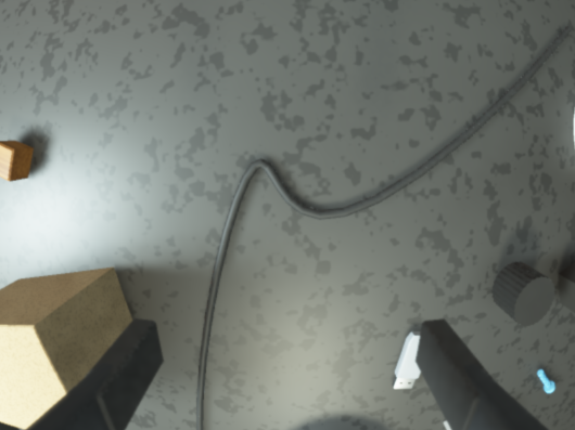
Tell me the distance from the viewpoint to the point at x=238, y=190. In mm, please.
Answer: 193
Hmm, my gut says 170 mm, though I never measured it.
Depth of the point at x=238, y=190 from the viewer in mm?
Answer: 193
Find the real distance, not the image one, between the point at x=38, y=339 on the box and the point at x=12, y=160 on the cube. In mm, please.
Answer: 129
